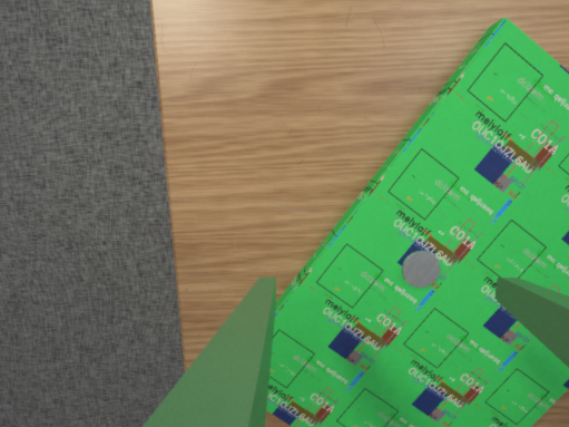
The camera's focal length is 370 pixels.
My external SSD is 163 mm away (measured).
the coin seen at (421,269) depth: 201 mm.
